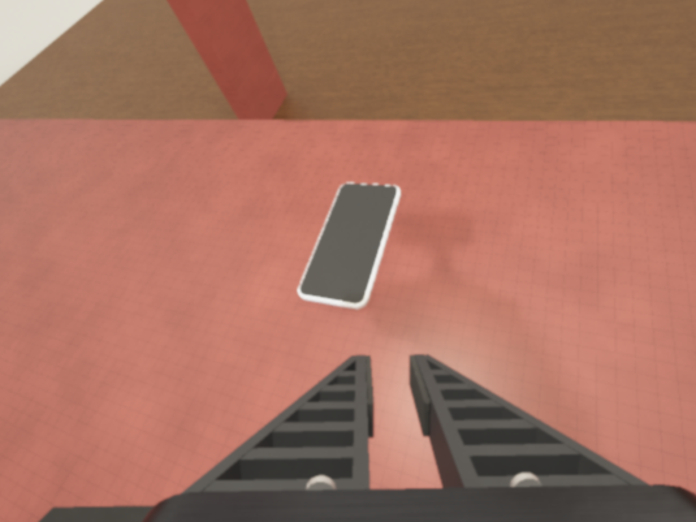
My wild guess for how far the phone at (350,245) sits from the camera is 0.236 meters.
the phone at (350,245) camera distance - 0.35 meters
